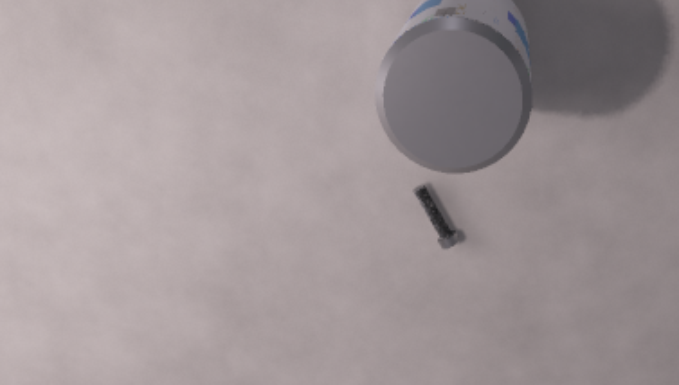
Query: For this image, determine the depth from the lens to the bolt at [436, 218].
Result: ~19.2 inches
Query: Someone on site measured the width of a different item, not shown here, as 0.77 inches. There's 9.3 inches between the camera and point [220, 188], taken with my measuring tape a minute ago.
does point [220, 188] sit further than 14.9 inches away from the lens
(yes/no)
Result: no
